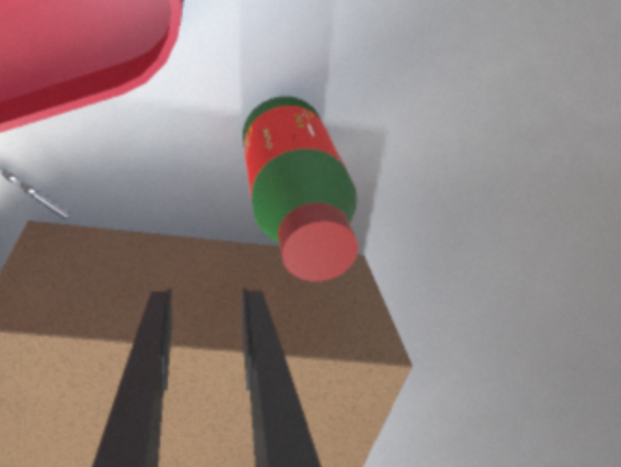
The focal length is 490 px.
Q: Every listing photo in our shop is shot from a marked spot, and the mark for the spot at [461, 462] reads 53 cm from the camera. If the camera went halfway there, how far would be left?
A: That would be 26.5 cm.
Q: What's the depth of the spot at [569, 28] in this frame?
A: The range from the camera to the spot at [569, 28] is 28.4 cm.
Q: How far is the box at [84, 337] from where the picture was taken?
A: In camera coordinates, the box at [84, 337] has a depth of 23.7 cm.
